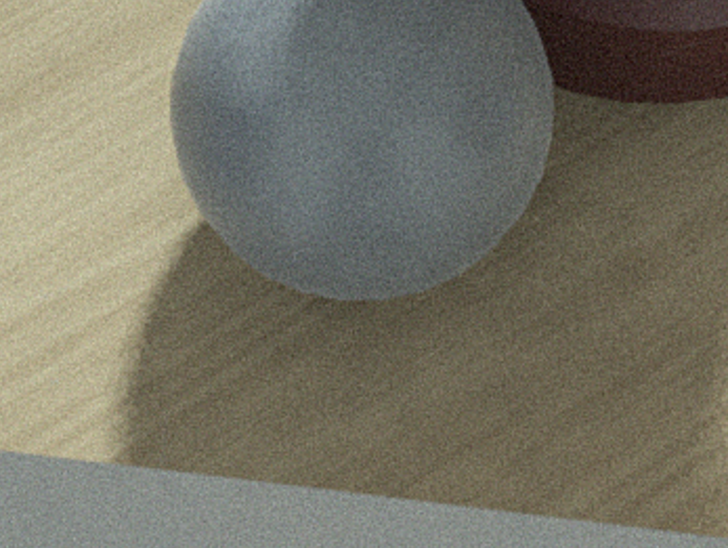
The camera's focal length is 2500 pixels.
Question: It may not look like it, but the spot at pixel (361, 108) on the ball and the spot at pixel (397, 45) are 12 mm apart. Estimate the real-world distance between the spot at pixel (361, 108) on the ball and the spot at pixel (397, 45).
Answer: From what you told me, 12 mm.

